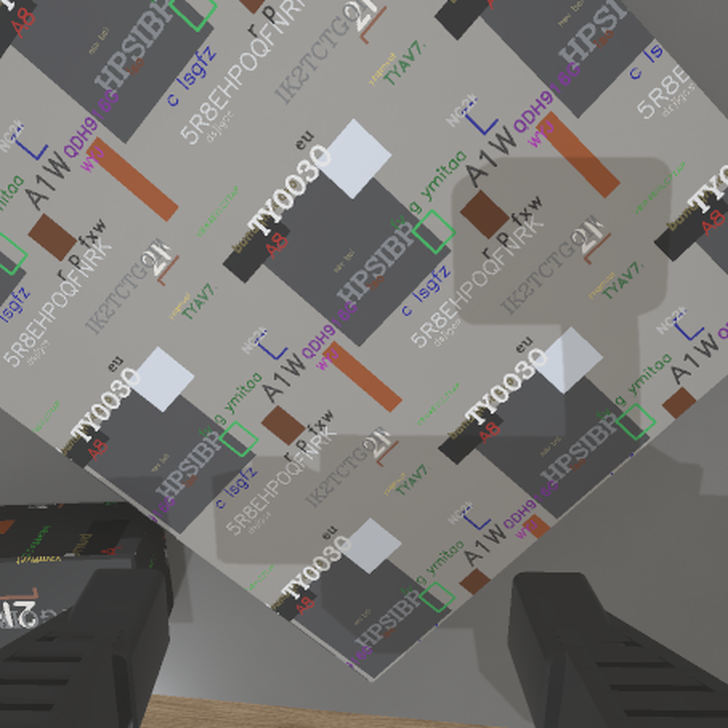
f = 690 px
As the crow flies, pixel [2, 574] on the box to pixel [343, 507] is 8.7 centimeters.
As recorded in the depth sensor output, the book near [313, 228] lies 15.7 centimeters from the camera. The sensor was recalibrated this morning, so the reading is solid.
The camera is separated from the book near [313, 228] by 15.7 centimeters.
